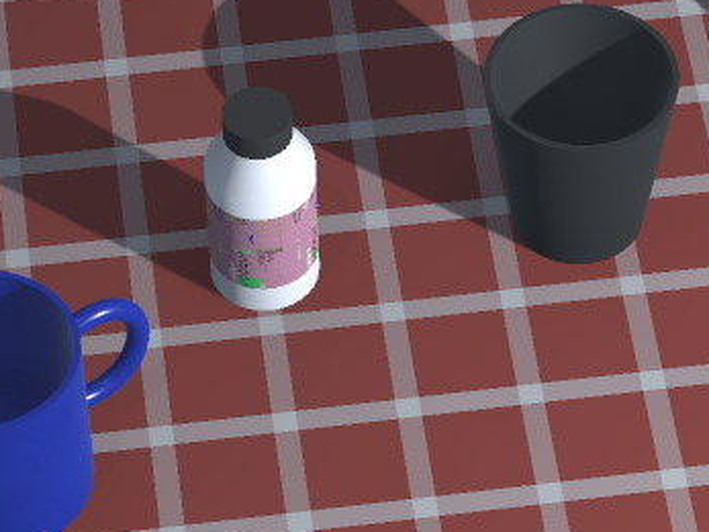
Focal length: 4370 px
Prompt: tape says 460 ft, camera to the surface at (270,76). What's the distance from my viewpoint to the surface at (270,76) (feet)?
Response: Roughly 6.6 ft. The 460 ft figure must have the wrong number or unit.

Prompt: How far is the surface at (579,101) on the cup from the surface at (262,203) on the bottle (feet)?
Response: About 0.5 ft

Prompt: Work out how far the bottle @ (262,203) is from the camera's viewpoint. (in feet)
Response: About 6.1 ft

